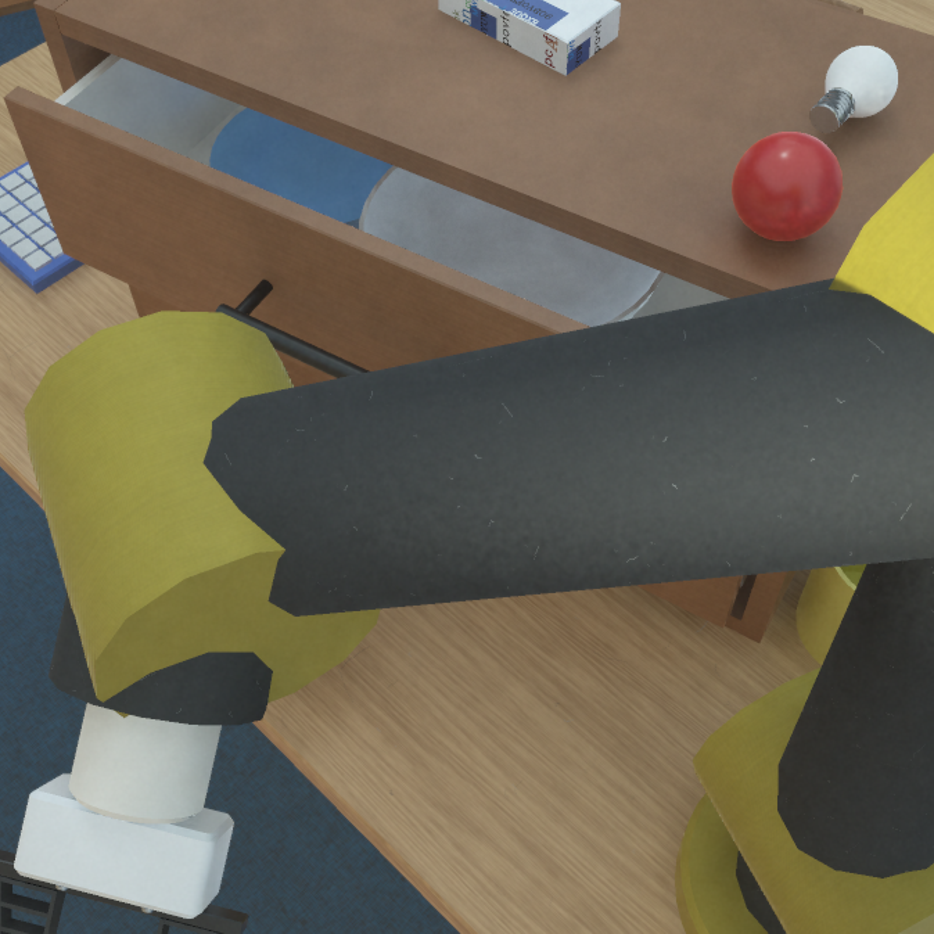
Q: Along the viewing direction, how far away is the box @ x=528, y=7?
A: 67.3 centimetres
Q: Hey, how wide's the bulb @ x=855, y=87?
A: 3.3 centimetres
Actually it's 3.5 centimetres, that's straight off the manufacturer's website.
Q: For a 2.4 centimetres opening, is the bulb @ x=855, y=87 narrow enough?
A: No
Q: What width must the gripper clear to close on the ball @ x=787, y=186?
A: 5.2 centimetres
